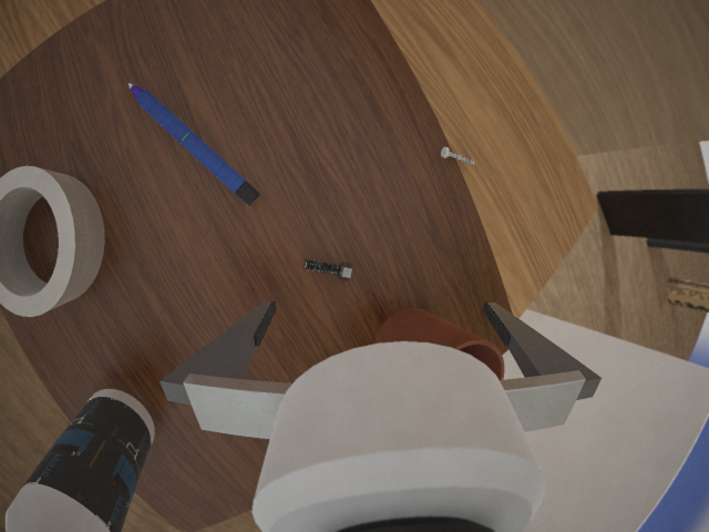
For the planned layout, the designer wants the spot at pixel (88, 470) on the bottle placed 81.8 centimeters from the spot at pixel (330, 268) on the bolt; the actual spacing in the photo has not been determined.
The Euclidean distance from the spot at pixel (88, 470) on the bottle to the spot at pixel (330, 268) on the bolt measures 22.4 centimeters.
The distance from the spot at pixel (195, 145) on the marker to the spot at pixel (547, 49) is 54.7 centimeters.
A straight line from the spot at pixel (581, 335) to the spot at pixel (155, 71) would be 80.4 centimeters long.
